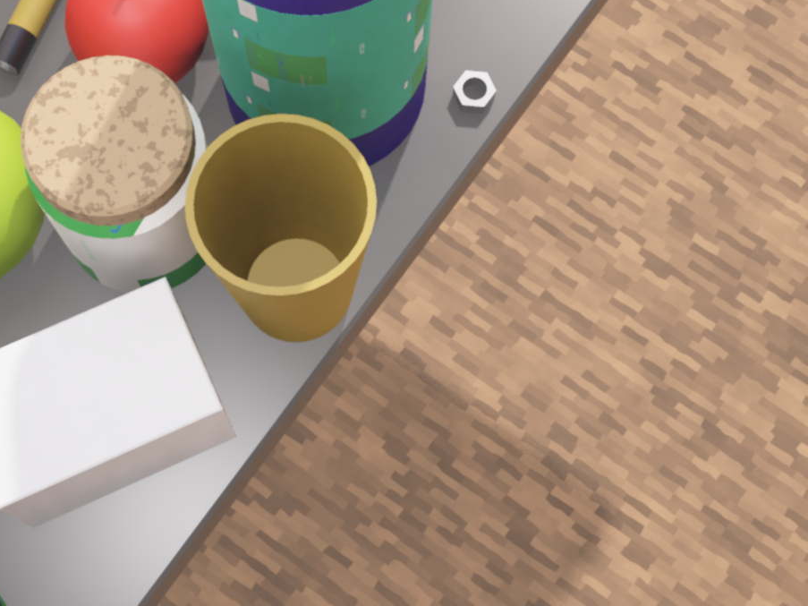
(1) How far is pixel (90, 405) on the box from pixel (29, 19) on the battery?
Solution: The distance is about 19 centimeters.
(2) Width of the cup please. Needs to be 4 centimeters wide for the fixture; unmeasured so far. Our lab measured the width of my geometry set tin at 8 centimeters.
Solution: roughly 7 centimeters
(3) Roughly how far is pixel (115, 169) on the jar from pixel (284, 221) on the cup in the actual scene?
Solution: Just about 10 centimeters.
